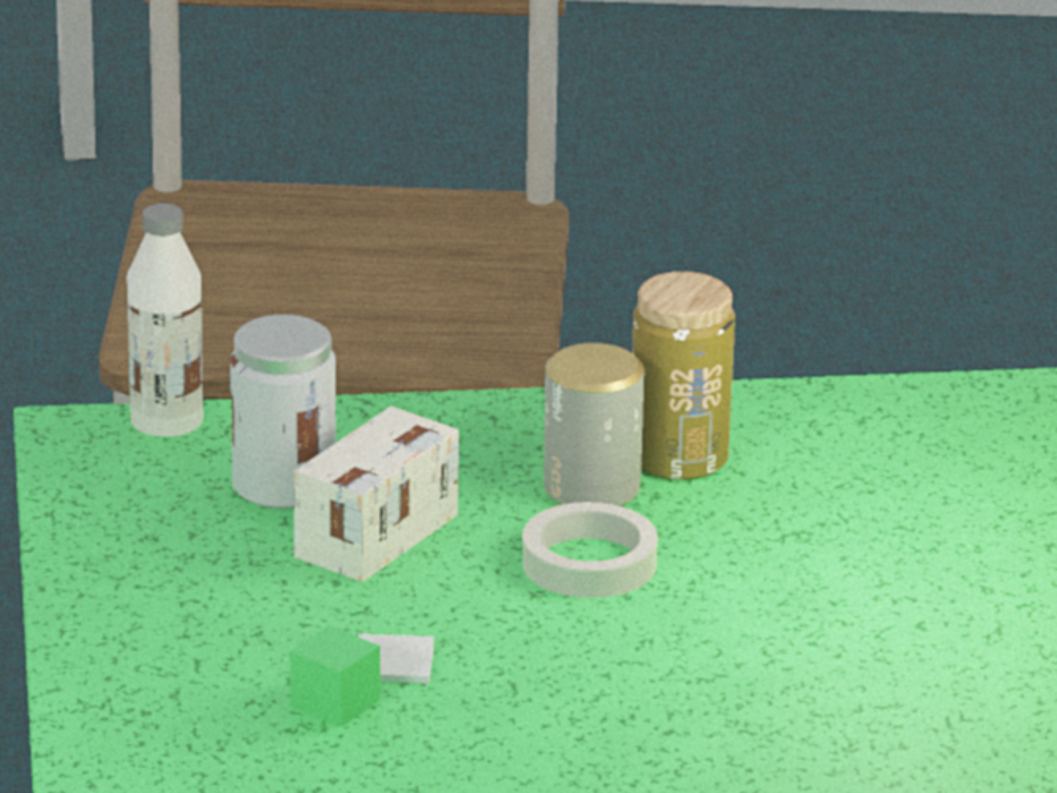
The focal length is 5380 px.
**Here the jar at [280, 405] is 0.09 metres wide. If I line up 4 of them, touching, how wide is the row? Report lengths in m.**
0.36

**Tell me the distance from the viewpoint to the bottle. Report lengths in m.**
4.82

